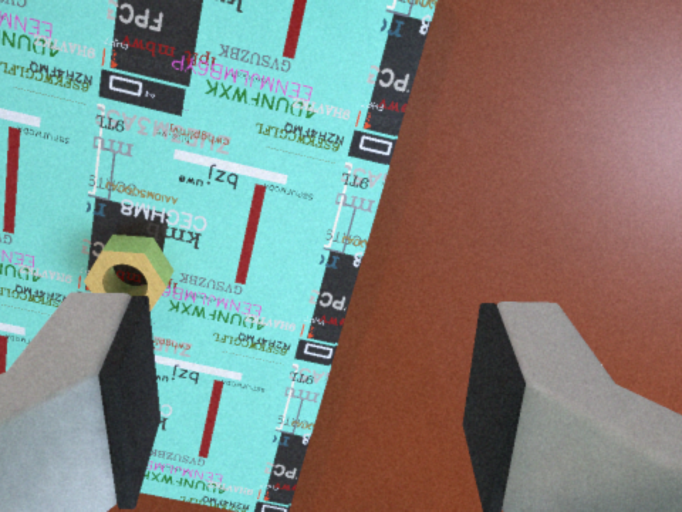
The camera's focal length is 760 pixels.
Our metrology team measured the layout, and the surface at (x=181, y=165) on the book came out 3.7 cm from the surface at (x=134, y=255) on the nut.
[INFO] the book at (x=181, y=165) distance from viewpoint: 27.8 cm.
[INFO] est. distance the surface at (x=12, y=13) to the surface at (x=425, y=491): 27 cm.
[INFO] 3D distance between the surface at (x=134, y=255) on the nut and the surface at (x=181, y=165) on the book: 3.7 cm.
